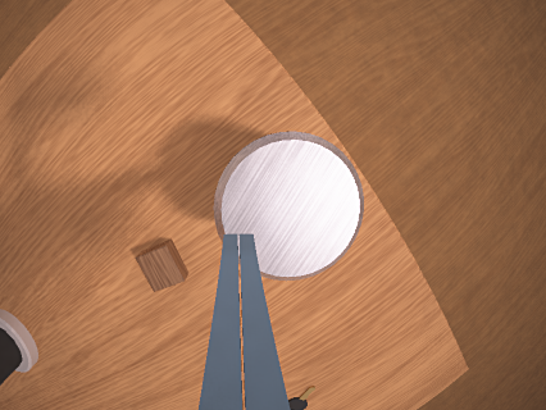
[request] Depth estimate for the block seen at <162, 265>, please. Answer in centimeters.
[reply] approx. 23.1 centimetres
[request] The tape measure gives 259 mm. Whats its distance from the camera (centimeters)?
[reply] 25.9 centimetres
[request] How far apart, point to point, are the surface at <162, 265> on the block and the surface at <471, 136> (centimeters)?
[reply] approx. 122.2 centimetres
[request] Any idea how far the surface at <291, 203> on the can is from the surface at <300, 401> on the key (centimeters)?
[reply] approx. 30.9 centimetres
